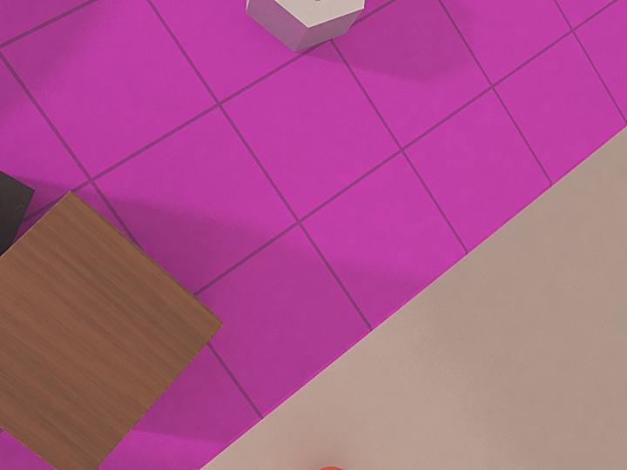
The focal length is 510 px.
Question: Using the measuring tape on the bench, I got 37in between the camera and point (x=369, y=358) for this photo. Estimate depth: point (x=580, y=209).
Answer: Point (x=580, y=209) has a depth from the camera of 42.8in.

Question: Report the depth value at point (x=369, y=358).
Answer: Point (x=369, y=358) sits 37in from the camera.

